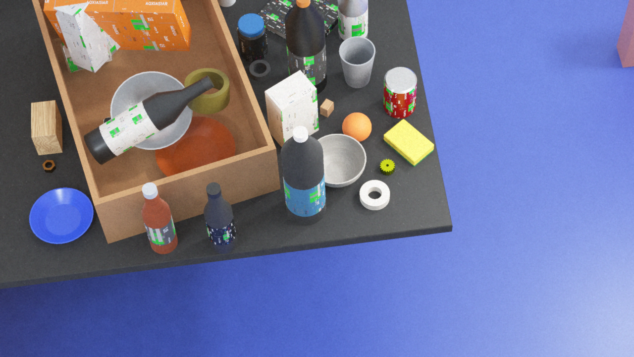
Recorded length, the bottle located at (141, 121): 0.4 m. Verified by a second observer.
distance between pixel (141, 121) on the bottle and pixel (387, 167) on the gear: 0.7 m.
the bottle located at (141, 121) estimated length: 0.4 m.
